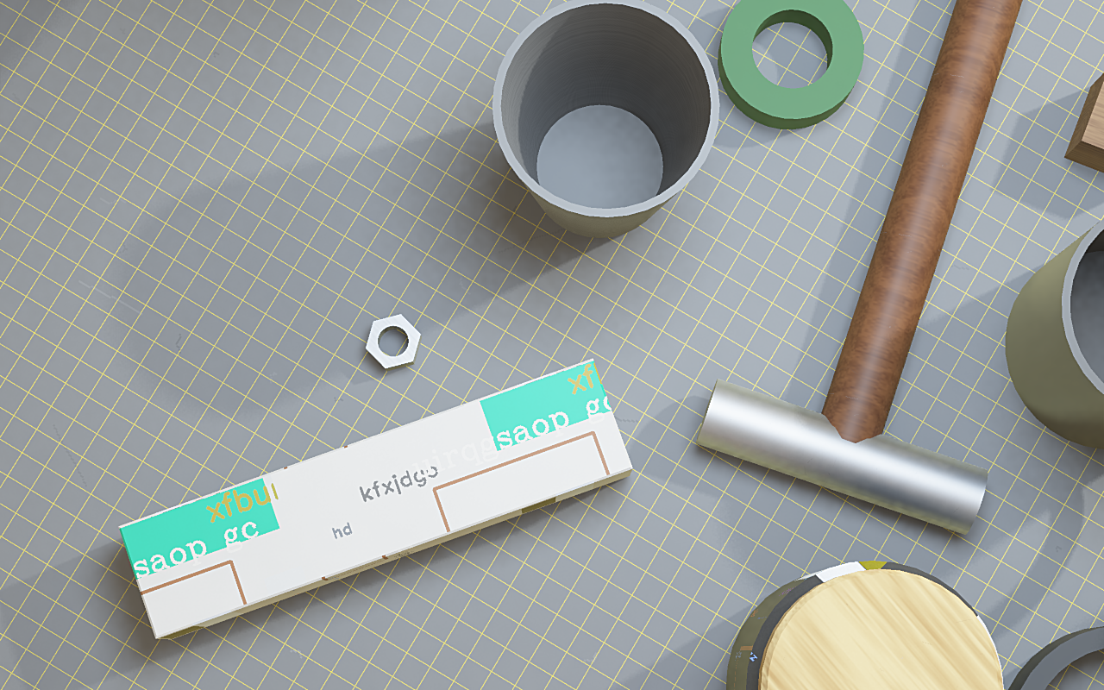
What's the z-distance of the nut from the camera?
It's about 92.3 cm away.
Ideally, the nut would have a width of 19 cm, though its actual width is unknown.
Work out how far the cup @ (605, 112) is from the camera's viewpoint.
Maybe 94.1 cm.
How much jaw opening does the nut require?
Somewhere near 2.3 cm.
